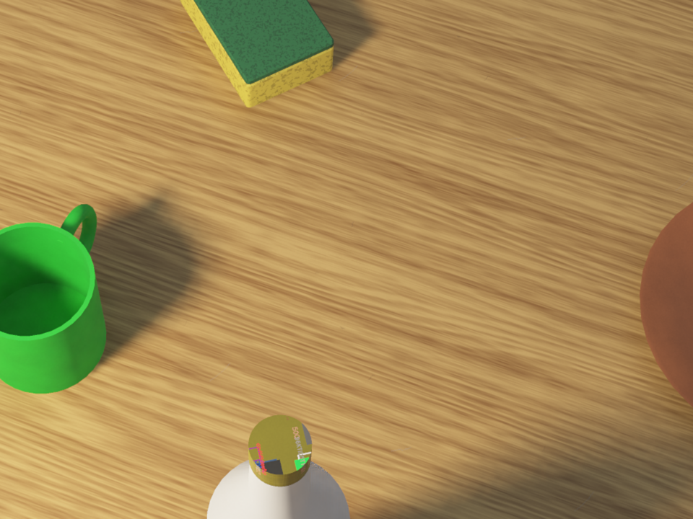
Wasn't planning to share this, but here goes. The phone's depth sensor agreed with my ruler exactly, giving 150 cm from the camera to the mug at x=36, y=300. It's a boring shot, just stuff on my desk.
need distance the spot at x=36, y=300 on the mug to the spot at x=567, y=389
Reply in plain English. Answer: It comes to 46.7 cm.
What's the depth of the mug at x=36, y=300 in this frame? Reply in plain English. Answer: From what you told me, 150 cm.
